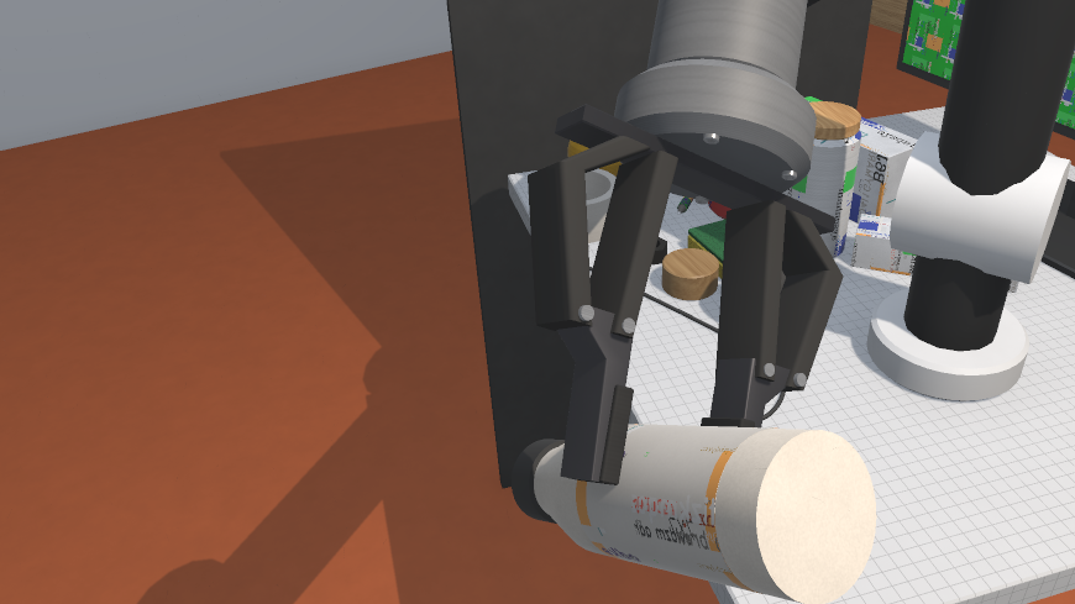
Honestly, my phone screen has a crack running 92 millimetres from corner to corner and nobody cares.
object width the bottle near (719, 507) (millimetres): 41
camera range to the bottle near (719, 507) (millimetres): 230
